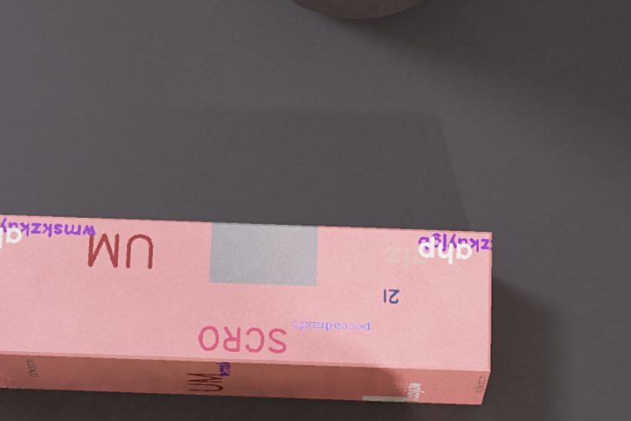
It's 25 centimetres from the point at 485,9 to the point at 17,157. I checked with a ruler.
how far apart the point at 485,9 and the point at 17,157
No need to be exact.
25 centimetres
